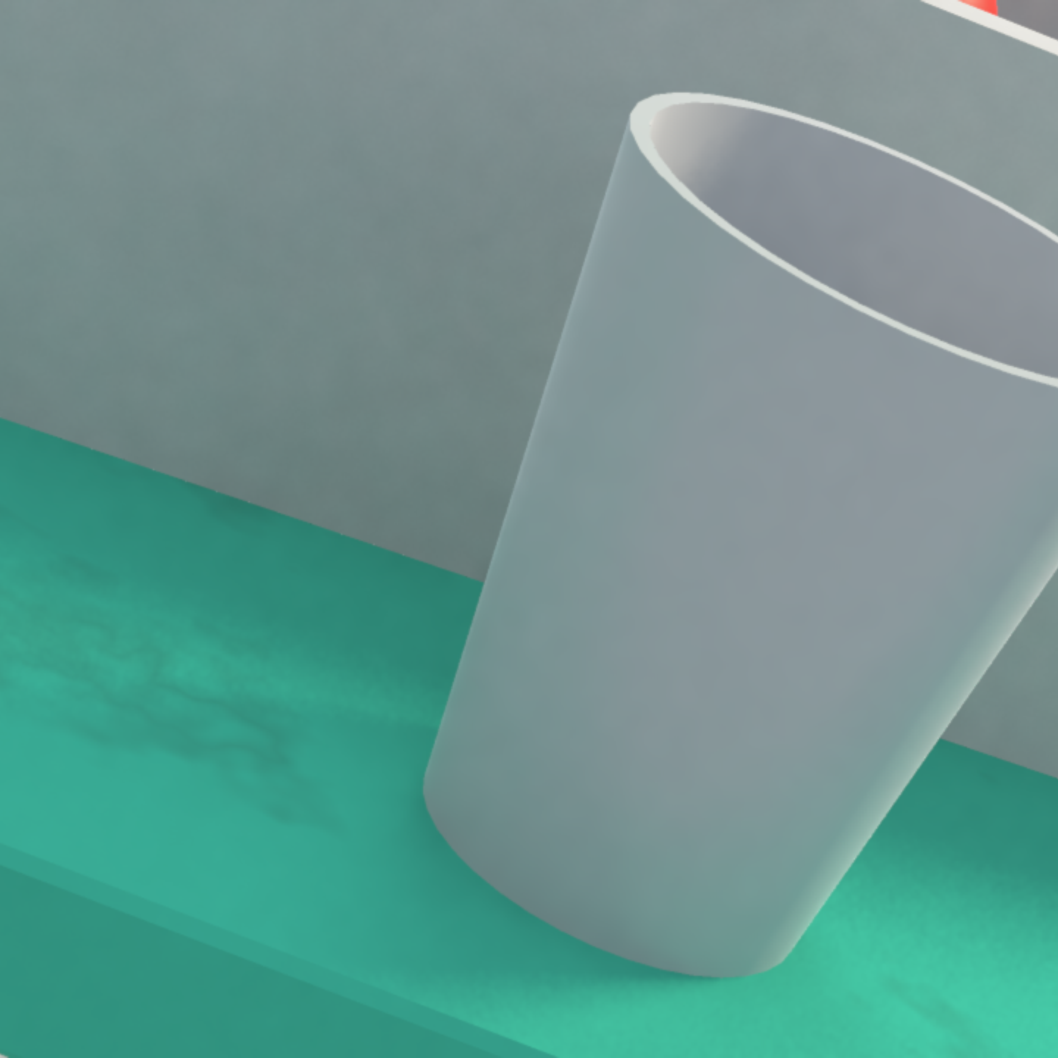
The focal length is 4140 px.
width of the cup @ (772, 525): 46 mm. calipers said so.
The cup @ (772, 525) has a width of 46 mm.
